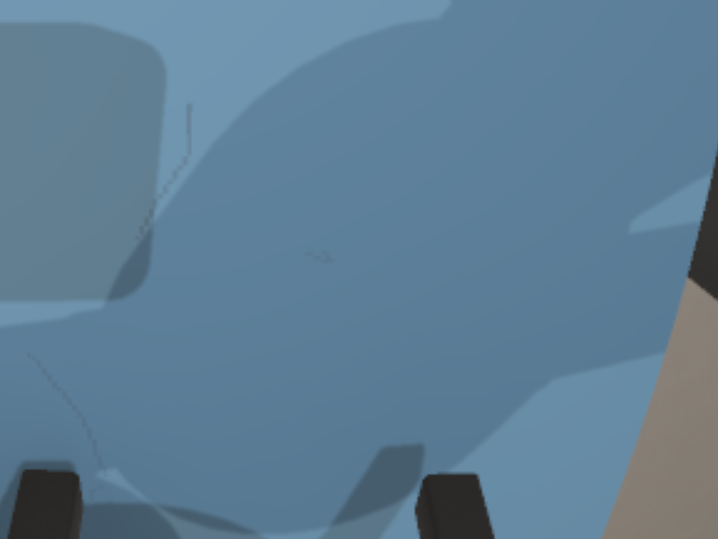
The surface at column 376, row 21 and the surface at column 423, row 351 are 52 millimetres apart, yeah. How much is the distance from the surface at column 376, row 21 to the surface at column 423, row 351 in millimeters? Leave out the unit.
52
